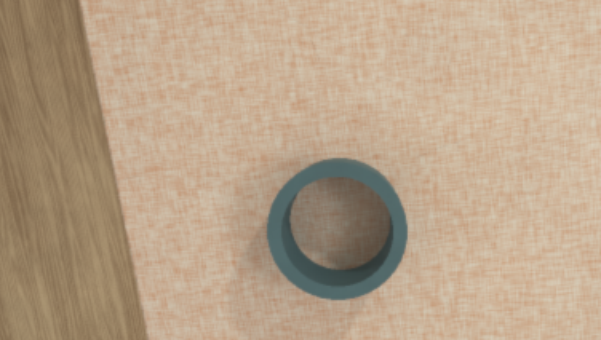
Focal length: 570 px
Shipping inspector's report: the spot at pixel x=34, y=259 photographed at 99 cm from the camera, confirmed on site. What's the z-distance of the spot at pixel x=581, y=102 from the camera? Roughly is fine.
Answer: 30 cm
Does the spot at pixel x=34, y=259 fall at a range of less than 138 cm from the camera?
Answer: yes
